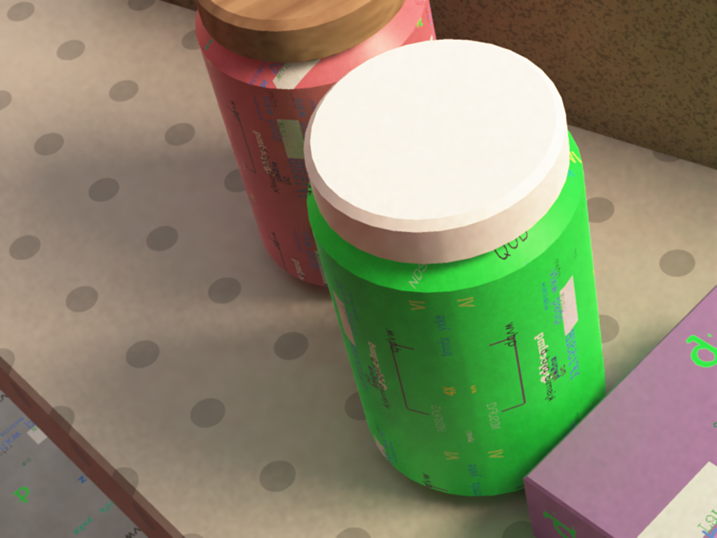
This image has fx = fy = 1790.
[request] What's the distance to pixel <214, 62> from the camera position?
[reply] 47.4 centimetres
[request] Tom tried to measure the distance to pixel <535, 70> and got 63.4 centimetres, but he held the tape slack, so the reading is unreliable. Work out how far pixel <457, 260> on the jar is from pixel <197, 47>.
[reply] 23.7 centimetres
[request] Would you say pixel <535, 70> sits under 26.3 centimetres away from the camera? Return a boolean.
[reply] False
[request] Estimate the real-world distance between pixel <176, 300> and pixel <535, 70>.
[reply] 16.6 centimetres
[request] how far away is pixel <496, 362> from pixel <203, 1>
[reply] 12.2 centimetres
